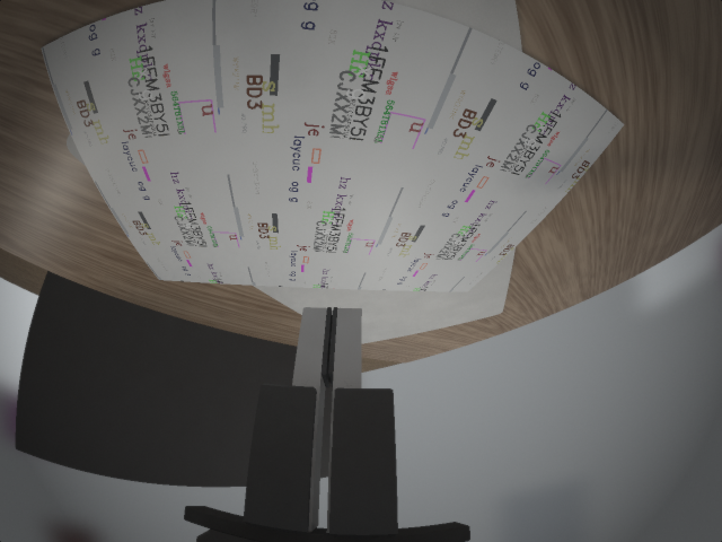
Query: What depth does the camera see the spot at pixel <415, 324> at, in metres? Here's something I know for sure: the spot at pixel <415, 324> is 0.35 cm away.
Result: I think there's been a mix-up: it looks like 0.35 metres, not 0.35 cm.
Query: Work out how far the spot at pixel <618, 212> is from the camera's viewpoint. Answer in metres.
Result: around 0.16 metres
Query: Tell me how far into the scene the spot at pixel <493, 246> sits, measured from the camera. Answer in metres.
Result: around 0.2 metres
